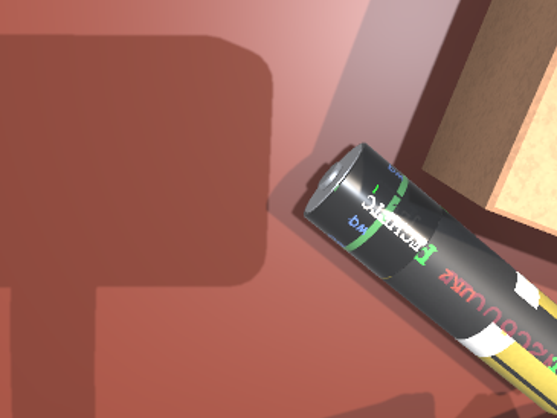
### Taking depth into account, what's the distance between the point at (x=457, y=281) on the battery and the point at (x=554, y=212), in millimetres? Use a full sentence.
The vector from the point at (x=457, y=281) on the battery to the point at (x=554, y=212) has a length of 33 mm.

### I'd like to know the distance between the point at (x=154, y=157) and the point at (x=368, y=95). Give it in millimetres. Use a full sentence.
The distance from the point at (x=154, y=157) to the point at (x=368, y=95) is 45 mm.

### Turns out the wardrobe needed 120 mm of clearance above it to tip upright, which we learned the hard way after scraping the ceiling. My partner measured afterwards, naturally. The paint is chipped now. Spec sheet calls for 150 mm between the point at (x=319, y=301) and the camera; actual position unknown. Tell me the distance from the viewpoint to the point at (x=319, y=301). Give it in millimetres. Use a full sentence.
Seen from the camera, the point at (x=319, y=301) lies at a depth of 141 mm.

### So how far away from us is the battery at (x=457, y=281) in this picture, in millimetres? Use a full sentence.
The battery at (x=457, y=281) is at a depth of 121 mm.

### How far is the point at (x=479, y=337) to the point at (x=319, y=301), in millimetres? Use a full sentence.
The vector from the point at (x=479, y=337) to the point at (x=319, y=301) has a length of 34 mm.

